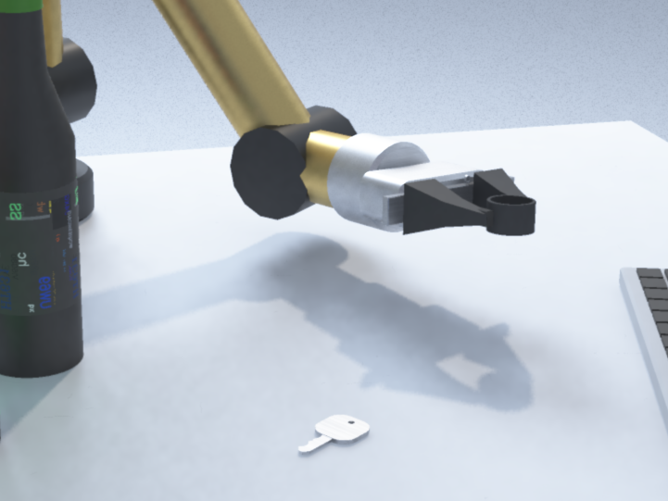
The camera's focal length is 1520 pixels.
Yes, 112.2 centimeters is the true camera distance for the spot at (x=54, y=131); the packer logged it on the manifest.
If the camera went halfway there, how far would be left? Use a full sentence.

It works out to 56.1 centimeters.

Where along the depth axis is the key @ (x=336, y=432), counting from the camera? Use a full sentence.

Measured from the camera, the key @ (x=336, y=432) is 109.3 centimeters away.

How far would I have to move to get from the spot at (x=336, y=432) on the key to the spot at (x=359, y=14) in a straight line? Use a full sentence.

A straight line from the spot at (x=336, y=432) on the key to the spot at (x=359, y=14) would be 566 centimeters long.

